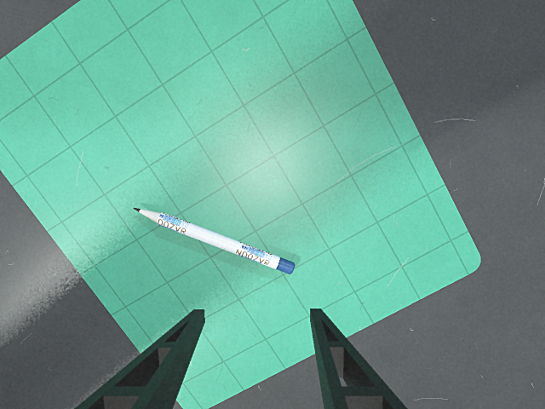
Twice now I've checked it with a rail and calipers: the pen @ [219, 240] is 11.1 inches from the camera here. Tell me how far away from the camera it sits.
11.1 inches
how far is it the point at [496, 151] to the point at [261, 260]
Roughly 9.2 inches
